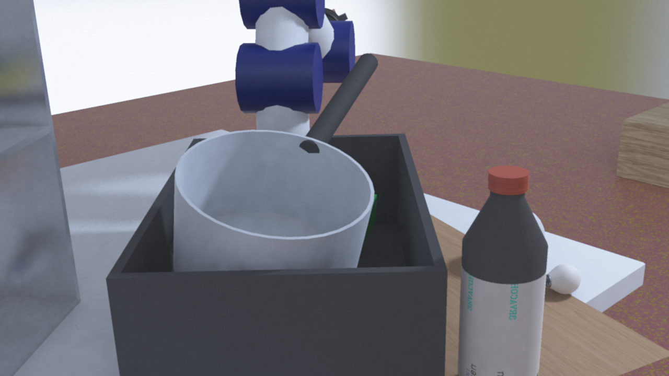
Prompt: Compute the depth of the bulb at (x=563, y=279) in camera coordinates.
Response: The camera is 0.77 meters from the bulb at (x=563, y=279).

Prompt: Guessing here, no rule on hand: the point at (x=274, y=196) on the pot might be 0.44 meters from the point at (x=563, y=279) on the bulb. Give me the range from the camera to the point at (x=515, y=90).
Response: About 5.529 meters from the camera.

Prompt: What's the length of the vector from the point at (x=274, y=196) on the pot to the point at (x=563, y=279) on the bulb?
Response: 0.304 meters or so.

